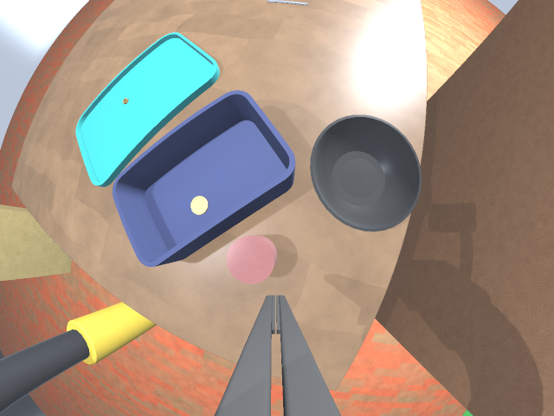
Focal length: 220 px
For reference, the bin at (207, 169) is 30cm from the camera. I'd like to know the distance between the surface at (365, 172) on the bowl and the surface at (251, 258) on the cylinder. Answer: 18.9cm
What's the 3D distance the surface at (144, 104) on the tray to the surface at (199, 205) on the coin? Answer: 23.2cm
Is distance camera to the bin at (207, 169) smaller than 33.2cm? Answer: yes
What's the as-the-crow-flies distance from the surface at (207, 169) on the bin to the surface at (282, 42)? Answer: 27.2cm
